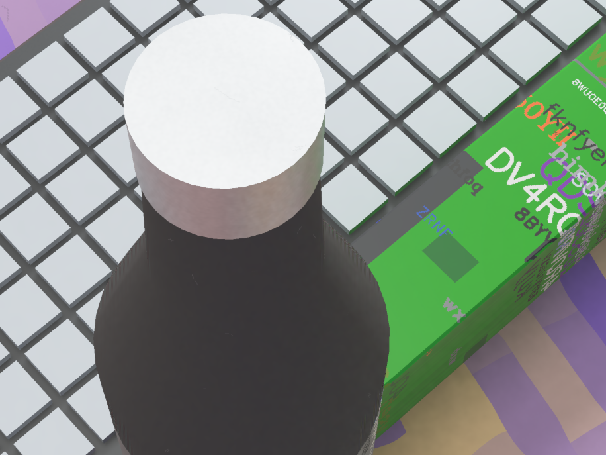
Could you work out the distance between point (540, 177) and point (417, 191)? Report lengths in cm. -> 3.5 centimeters.
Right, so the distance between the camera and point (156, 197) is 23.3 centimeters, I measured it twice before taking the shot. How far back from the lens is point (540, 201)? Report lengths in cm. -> 43 centimeters.
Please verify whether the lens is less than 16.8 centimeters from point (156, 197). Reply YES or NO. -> NO.
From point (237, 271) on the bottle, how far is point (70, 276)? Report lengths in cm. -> 20.9 centimeters.
